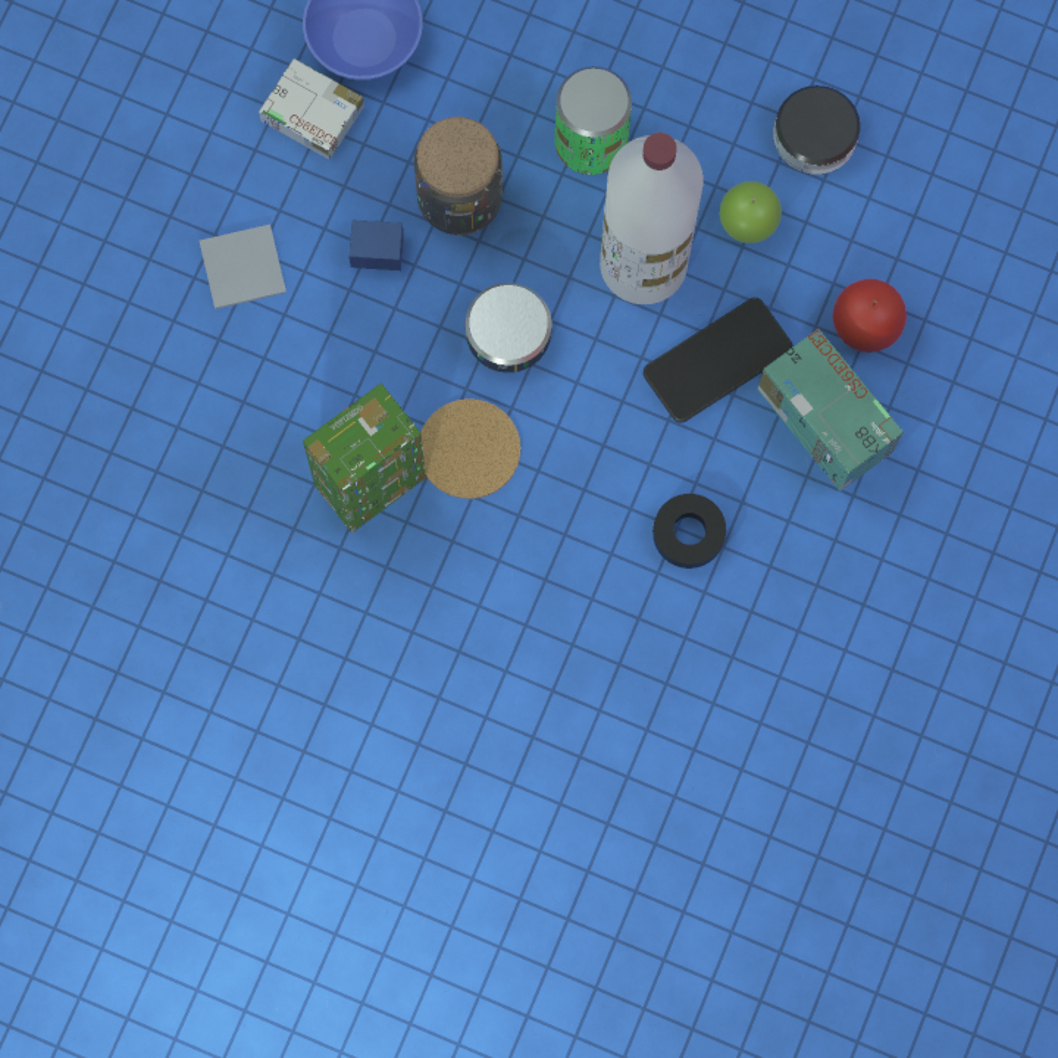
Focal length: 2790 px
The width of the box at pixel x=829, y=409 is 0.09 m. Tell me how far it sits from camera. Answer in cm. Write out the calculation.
Actual size = 9.0 cm (your figure)
Edge pixels: (796, 435), (862, 383)
Apparent size = sqrt((862 - 796)^2 + (435 - 383)^2) = 84 px
Depth = focal length * actual size / apparent size = 2790 * 9.0 / 84 = 298.9 cm
